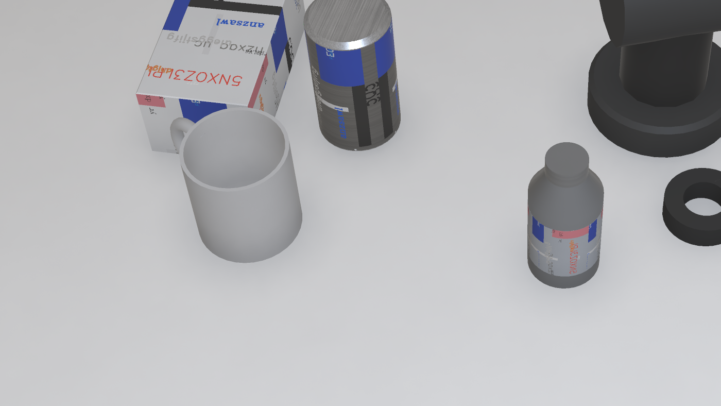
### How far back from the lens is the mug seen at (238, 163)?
About 46.5 inches.

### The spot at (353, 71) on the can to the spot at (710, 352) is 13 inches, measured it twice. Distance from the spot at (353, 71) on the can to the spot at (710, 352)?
13 inches.

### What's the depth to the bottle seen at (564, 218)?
About 41.5 inches.

